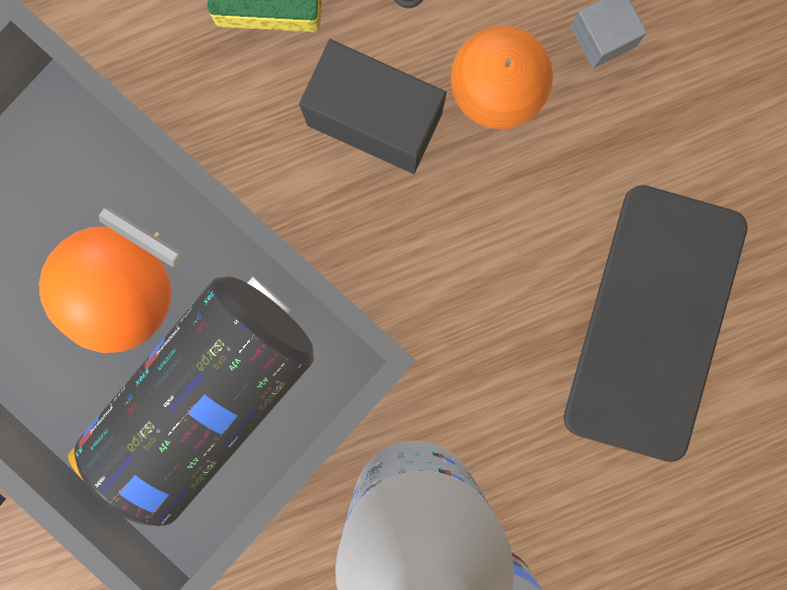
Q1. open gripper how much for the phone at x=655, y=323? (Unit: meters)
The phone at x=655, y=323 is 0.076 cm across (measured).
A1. That 0.076 cm doesn't fit this picture. I'd estimate 0.076 m.

